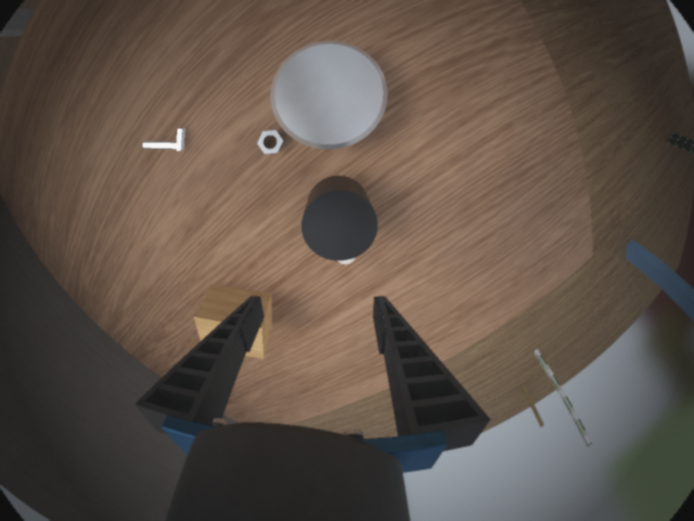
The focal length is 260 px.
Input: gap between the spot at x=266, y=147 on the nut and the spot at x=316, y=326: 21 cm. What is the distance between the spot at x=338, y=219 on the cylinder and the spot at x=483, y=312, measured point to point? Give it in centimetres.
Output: 25.4
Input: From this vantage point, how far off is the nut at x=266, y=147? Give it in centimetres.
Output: 19.4
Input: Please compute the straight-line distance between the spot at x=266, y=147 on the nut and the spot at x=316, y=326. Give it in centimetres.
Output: 21
